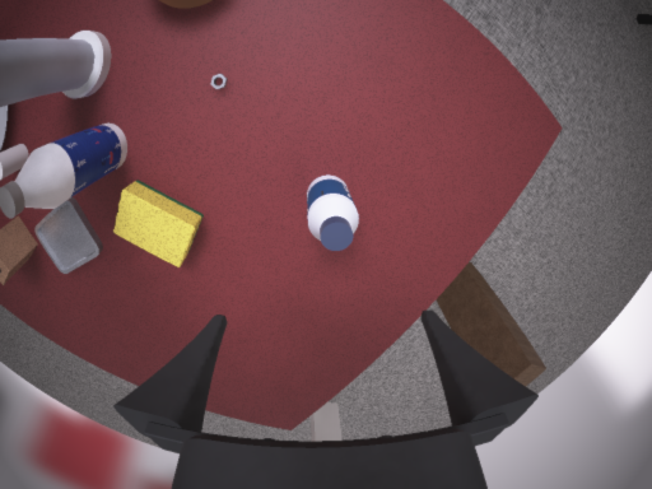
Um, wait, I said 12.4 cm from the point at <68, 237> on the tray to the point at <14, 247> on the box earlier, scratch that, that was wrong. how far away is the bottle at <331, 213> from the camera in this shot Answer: 26.2 cm
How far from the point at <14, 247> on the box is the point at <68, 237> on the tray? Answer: 13.1 cm
